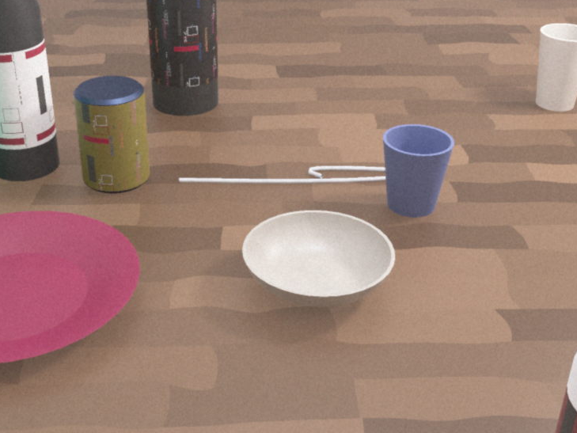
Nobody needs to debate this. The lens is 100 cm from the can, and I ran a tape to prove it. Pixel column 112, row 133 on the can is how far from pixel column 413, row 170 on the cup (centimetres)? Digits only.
36
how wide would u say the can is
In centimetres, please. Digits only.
8
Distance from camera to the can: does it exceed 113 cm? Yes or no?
no
